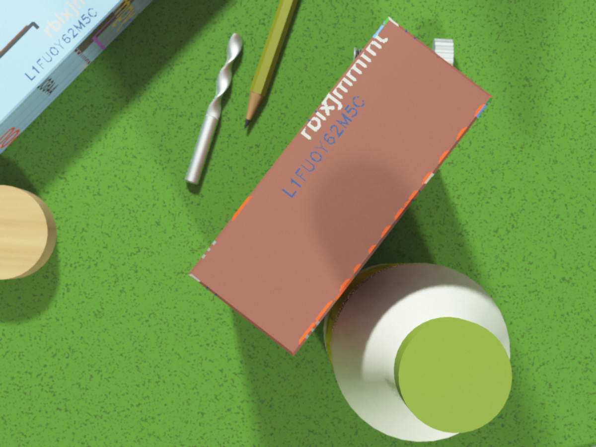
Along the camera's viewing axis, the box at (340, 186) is 0.389 m out.
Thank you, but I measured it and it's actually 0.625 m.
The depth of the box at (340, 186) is 0.625 m.
